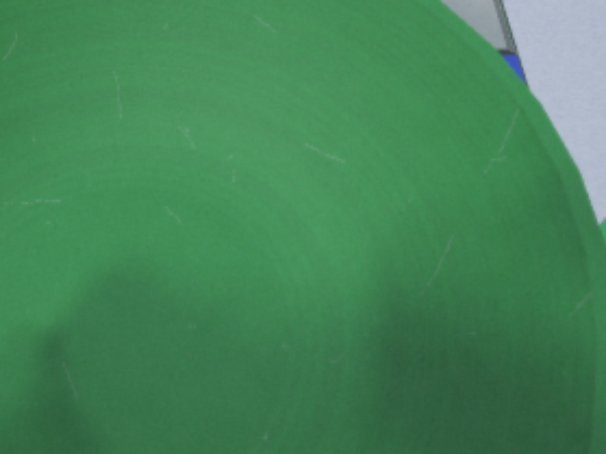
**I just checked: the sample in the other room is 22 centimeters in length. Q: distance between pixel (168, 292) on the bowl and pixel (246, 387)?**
Just about 2.4 centimeters.

